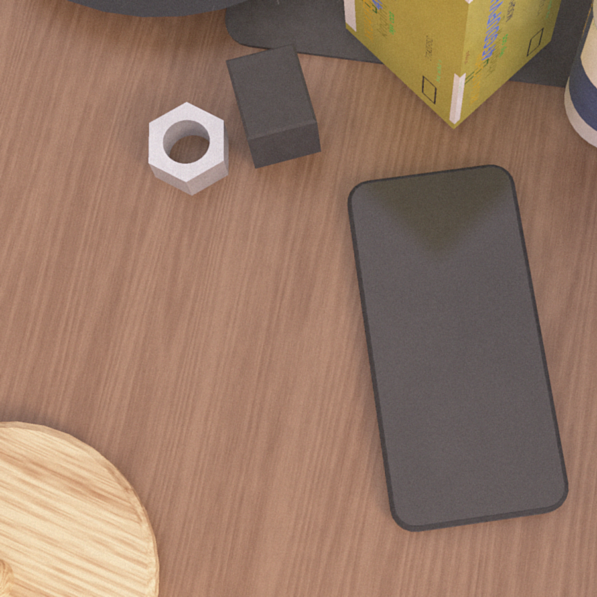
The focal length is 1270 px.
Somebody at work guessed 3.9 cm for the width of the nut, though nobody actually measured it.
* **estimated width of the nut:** 3.6 cm
